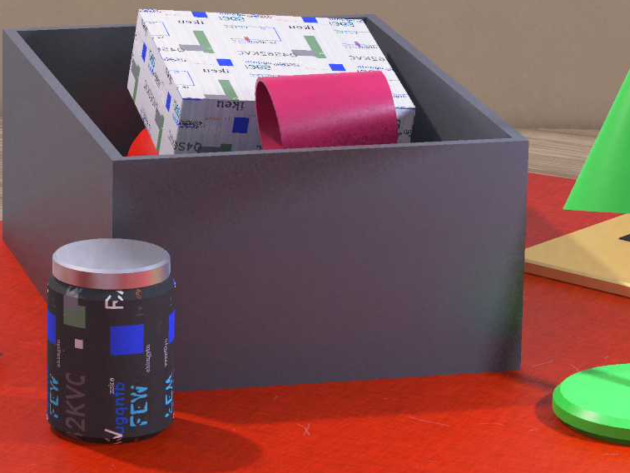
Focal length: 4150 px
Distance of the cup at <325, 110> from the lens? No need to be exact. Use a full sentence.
The cup at <325, 110> has a depth from the camera of 296 cm.

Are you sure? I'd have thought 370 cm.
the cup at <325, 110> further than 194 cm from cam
yes

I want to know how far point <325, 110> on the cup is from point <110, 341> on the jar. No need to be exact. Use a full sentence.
The direct distance between point <325, 110> on the cup and point <110, 341> on the jar works out to 29 cm.

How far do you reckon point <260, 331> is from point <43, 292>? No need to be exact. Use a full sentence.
From point <260, 331> to point <43, 292> it is 26 cm.

